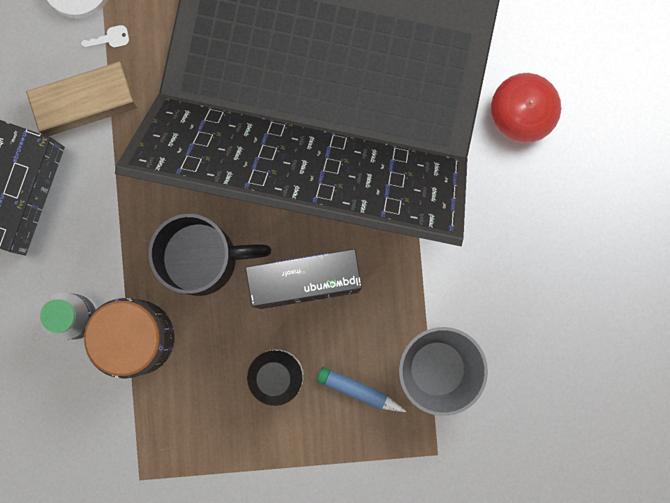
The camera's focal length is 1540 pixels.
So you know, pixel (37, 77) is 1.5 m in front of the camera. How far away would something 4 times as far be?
6 m
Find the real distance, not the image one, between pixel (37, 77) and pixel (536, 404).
0.58 m
